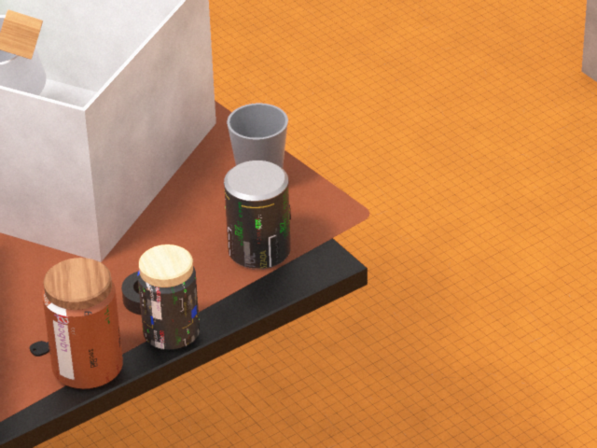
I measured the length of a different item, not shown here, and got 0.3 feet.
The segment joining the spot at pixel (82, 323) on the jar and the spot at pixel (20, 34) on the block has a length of 1.4 feet.
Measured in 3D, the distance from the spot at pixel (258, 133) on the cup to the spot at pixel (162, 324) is 1.2 feet.
